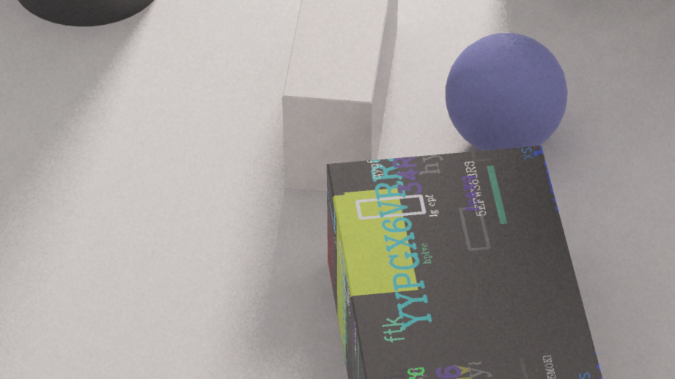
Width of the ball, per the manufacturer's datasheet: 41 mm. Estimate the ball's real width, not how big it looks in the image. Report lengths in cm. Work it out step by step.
Actual size ≈ 4.1 cm, as given
There's nothing to calculate: the width is 4.1 cm.
